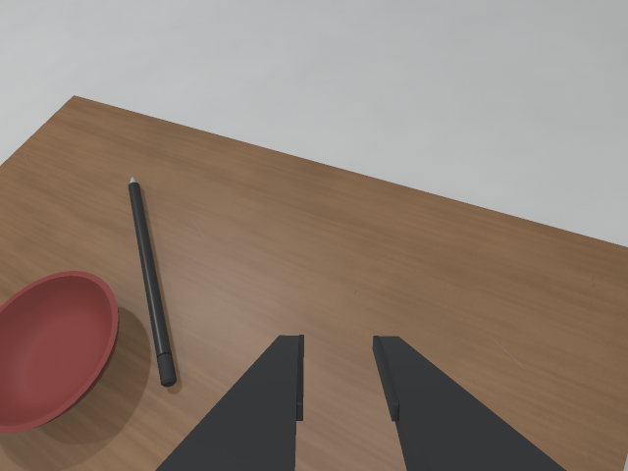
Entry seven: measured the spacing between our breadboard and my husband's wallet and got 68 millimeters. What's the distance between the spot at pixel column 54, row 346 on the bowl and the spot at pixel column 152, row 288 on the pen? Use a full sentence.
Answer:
The Euclidean distance from the spot at pixel column 54, row 346 on the bowl to the spot at pixel column 152, row 288 on the pen measures 57 millimeters.
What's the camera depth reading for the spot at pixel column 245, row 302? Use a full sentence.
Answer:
The depth of the spot at pixel column 245, row 302 is 235 millimeters.
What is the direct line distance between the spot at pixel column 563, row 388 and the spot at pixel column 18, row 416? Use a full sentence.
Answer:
The spot at pixel column 563, row 388 and the spot at pixel column 18, row 416 are 231 millimeters apart.
